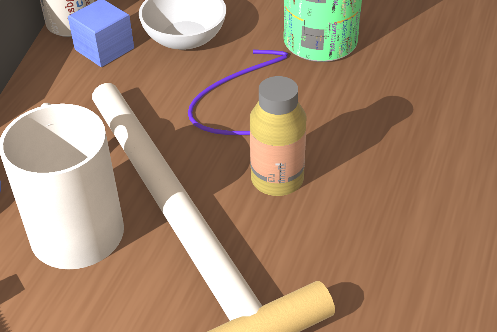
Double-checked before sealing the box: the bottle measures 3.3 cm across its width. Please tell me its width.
3.3 cm
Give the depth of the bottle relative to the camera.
roughly 46.5 cm
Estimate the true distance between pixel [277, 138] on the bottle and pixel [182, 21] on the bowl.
roughly 20.3 cm
